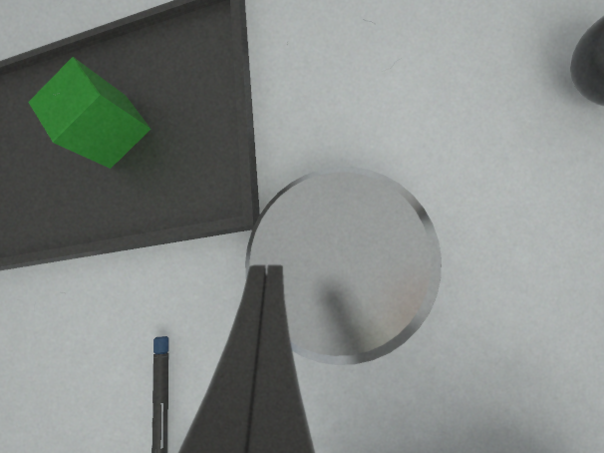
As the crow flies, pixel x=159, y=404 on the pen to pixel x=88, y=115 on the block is 16 cm.
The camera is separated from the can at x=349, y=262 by 15 cm.
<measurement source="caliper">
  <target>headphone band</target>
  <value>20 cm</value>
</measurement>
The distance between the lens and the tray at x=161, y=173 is 23 cm.
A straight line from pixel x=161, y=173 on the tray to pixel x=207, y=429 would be 19 cm long.
